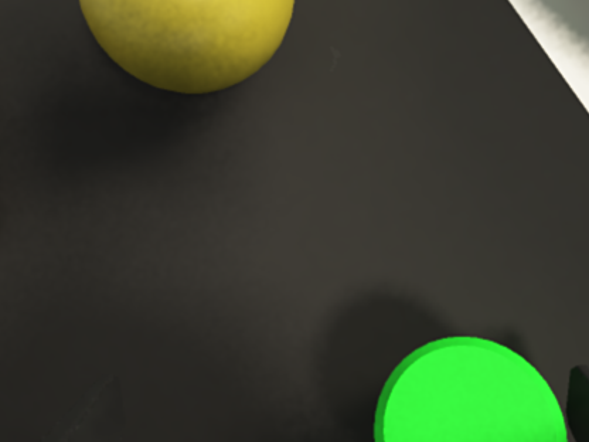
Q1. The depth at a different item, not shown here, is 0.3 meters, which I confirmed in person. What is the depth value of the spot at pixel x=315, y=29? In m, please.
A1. About 0.14 meters

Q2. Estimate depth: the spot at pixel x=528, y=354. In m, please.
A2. About 0.1 meters

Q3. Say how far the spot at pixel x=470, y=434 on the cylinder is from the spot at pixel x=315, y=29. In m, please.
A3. About 0.1 meters

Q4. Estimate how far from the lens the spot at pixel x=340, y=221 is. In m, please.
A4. About 0.12 meters

